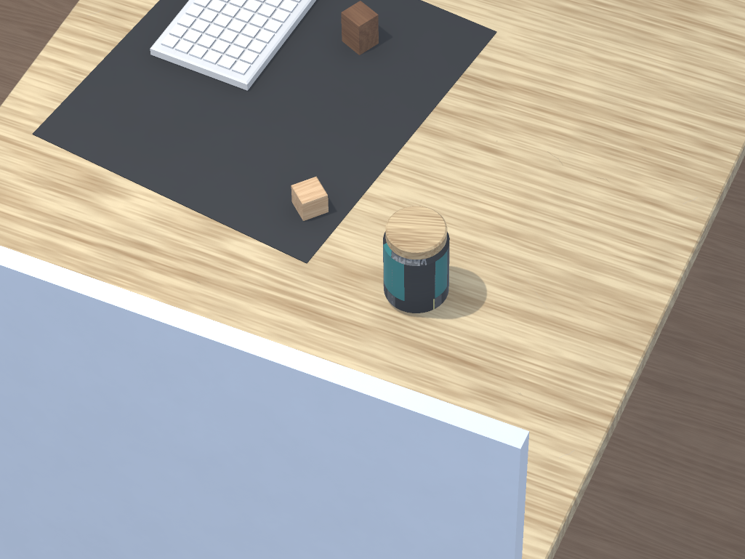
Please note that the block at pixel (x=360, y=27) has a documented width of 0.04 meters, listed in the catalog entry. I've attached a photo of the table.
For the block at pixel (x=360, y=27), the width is 0.04 meters.
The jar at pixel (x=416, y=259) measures 0.06 meters across.
